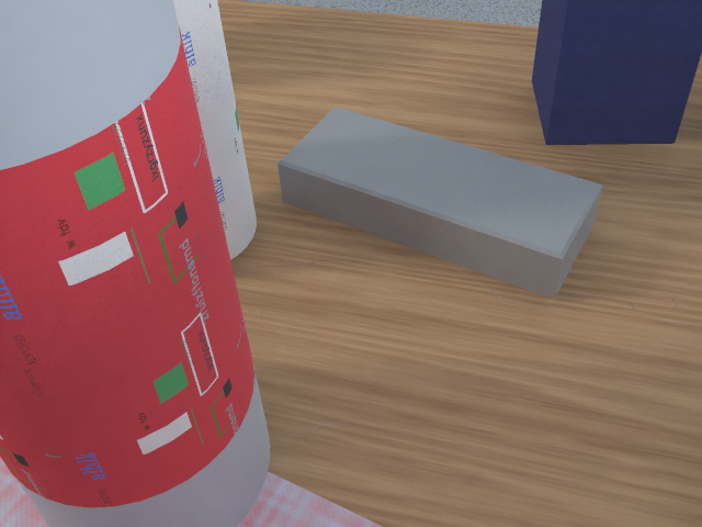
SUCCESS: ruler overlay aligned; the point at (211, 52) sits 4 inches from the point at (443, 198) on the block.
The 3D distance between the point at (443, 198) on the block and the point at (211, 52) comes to 4 inches.
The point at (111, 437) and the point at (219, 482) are 2 inches apart.
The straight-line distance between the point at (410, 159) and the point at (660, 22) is 4 inches.
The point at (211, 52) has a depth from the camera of 10 inches.
